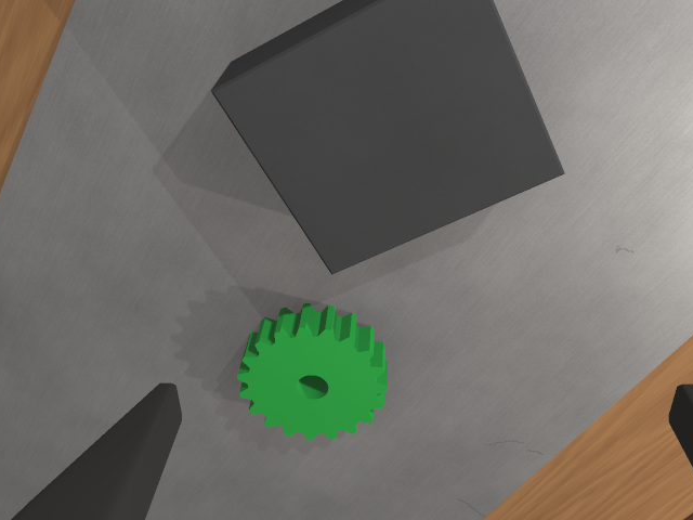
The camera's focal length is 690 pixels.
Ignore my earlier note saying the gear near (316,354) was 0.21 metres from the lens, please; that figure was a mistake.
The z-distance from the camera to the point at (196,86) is 0.23 metres.
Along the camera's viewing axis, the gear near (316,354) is 0.268 metres out.
